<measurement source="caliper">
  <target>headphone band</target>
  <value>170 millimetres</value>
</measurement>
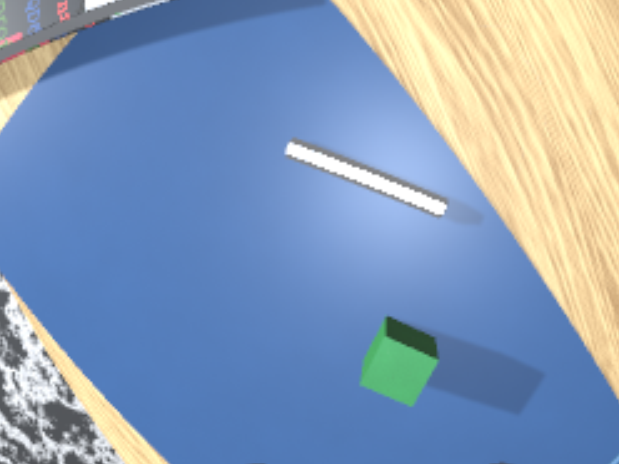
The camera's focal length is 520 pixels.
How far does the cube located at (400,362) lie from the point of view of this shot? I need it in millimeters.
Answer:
218 millimetres
